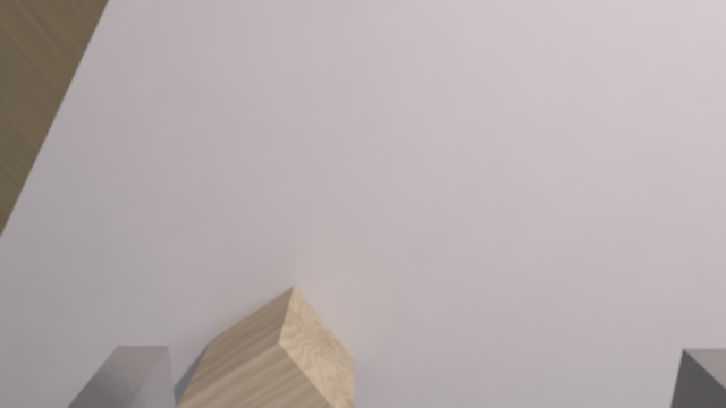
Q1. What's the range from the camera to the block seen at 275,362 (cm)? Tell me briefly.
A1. Estimated at 18 centimeters.

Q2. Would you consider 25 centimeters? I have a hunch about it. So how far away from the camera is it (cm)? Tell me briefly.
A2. The camera is 18 centimeters from the block seen at 275,362.

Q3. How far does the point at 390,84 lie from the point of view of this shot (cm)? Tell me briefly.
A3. 19.8 centimeters, roughly.

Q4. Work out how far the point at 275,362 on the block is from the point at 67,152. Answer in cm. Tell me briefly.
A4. roughly 11.8 centimeters

